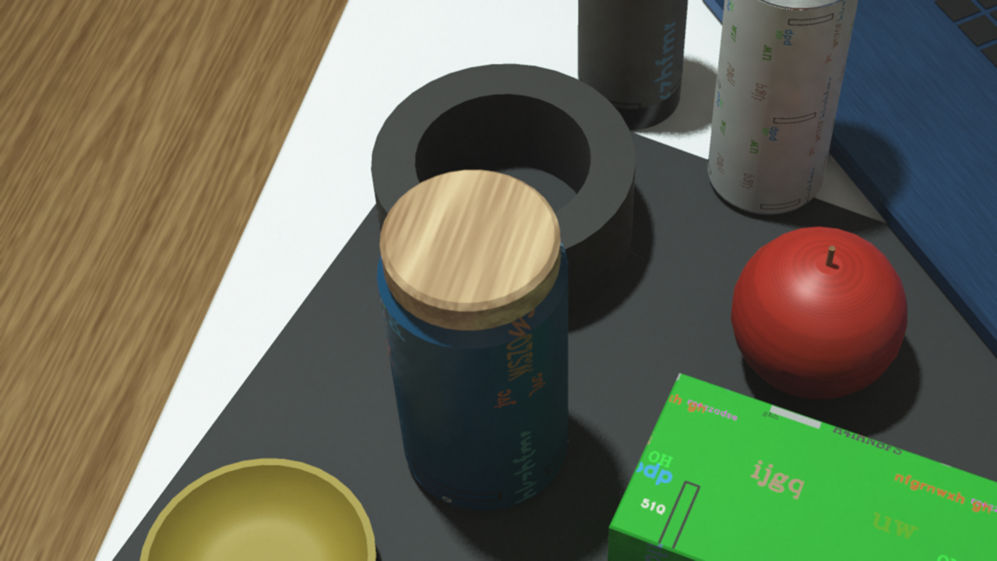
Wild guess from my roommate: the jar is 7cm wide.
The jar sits 54cm from the camera.
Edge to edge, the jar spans 6cm.
